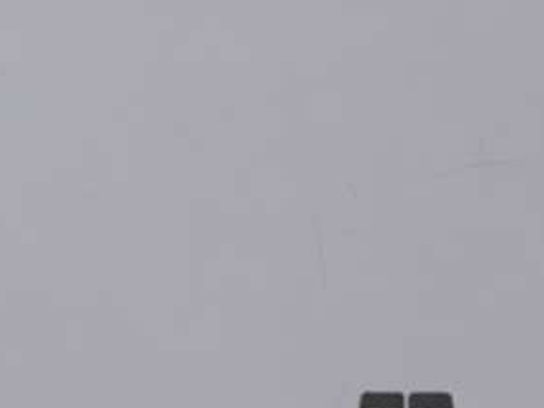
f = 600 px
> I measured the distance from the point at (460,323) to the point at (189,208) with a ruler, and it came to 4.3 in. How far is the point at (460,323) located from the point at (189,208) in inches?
4.3
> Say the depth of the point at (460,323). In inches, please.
8.2
